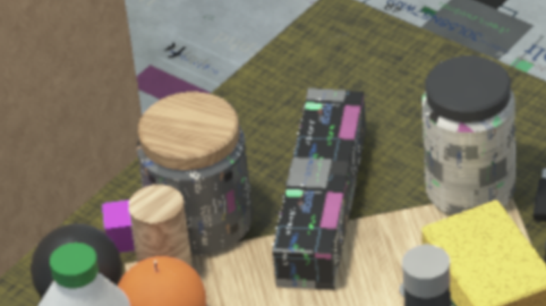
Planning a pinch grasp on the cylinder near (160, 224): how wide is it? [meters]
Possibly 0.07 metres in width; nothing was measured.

0.04

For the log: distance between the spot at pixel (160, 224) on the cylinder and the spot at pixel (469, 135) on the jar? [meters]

0.24

